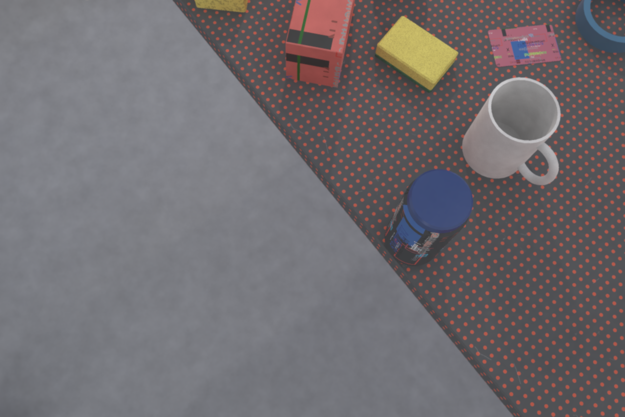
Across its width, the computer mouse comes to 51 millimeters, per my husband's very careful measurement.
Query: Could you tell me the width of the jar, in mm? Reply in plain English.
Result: Around 61 millimeters across.
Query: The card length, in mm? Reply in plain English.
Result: That's around 85 millimeters.
